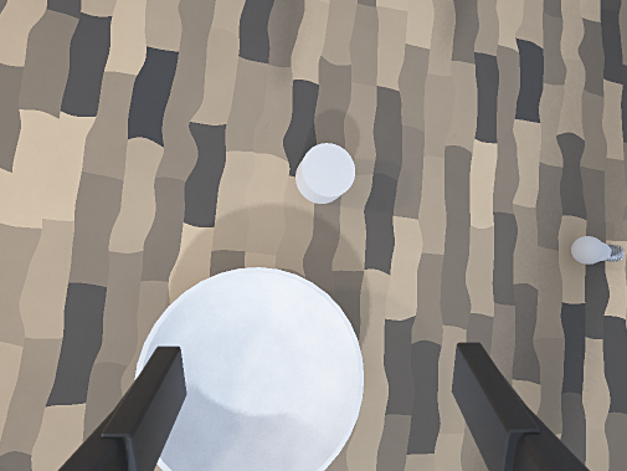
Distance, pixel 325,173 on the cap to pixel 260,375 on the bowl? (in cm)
14.1
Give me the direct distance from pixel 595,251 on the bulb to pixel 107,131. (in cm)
36.8
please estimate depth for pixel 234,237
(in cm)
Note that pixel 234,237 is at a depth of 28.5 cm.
28.5
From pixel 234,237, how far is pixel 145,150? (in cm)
8.2
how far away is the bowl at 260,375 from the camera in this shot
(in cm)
27.4
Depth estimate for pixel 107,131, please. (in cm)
27.5
